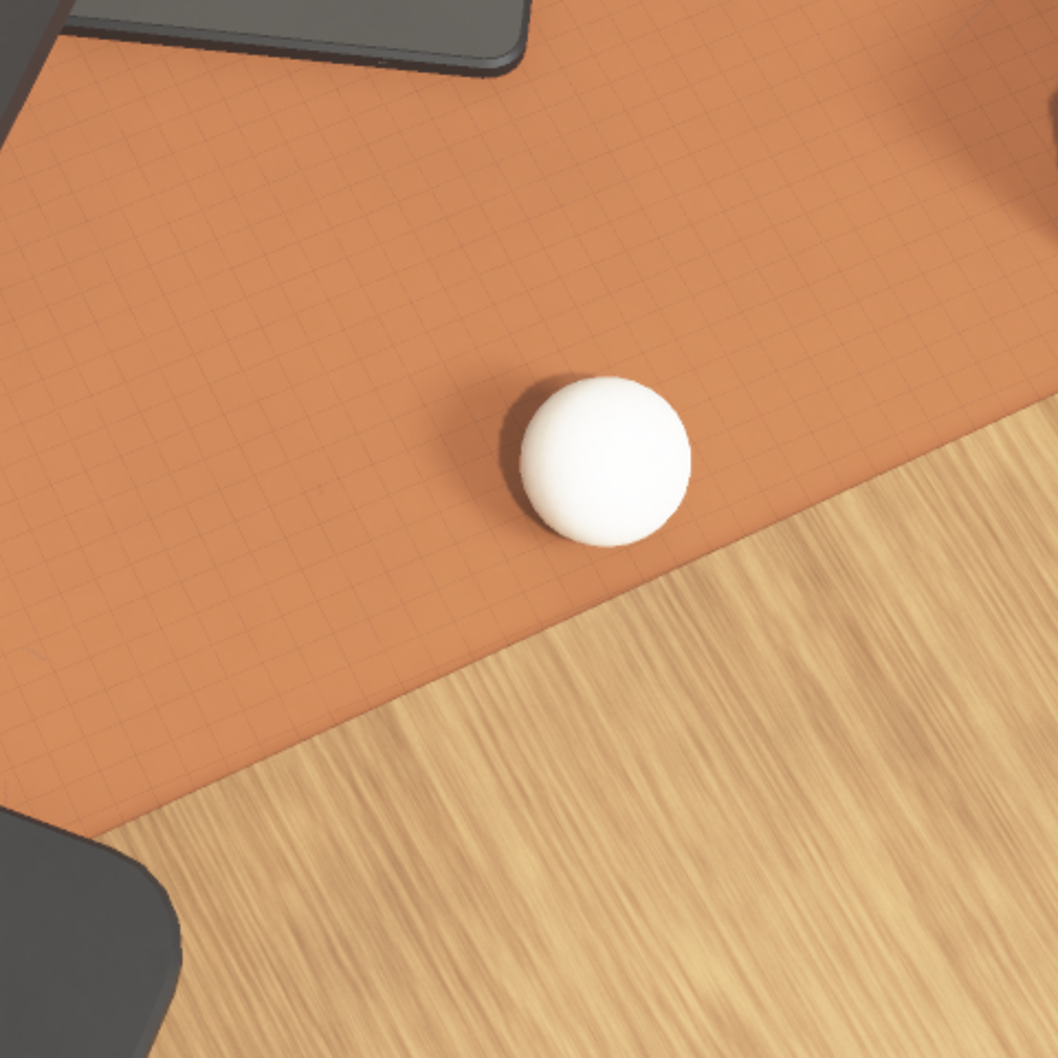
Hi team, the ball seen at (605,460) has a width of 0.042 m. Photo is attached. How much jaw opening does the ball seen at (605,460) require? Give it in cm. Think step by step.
True size ≈ 4.2 cm (given)
No estimate is needed, so the answer is 4.2 cm.
